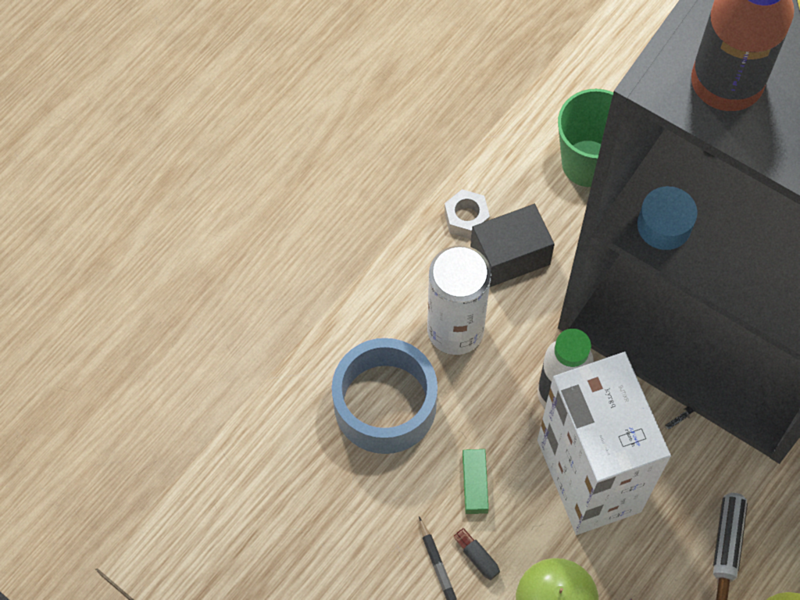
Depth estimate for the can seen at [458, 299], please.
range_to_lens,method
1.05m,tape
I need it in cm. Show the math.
Distance from the camera ≈ 105.0 cm (your figure)
No estimate is needed, so the answer is 105.0 cm.
